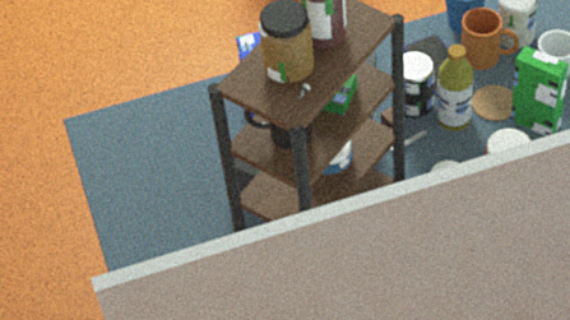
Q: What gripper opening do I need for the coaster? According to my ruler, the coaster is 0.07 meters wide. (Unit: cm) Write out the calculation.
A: Actual size ≈ 7.0 cm (your figure)
So the width is 7.0 cm.
